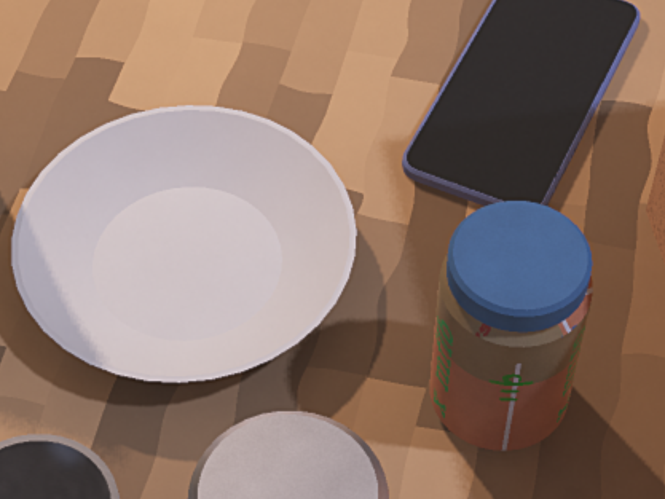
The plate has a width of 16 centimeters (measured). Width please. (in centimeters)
16
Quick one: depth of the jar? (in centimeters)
63.7
